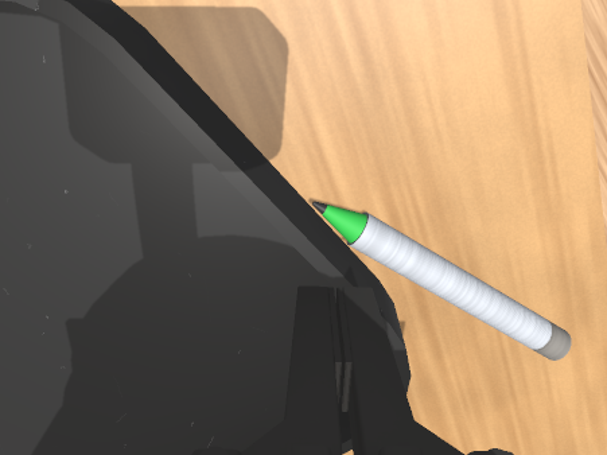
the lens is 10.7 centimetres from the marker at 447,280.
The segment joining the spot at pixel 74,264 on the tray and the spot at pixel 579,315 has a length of 12.4 centimetres.
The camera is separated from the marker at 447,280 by 10.7 centimetres.
